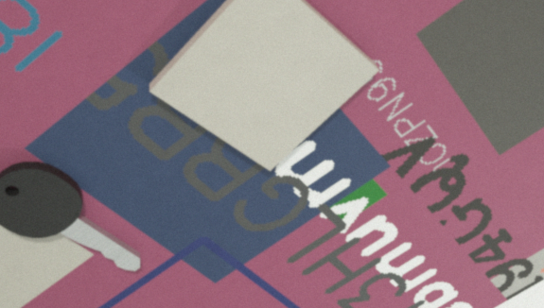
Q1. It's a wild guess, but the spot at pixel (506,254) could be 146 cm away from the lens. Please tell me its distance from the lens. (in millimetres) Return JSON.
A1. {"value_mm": 256}

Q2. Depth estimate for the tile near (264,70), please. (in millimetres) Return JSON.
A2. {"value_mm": 185}

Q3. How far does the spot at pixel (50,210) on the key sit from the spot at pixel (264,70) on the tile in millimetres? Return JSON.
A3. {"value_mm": 79}

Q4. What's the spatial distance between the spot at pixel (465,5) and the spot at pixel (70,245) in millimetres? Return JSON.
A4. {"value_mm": 145}

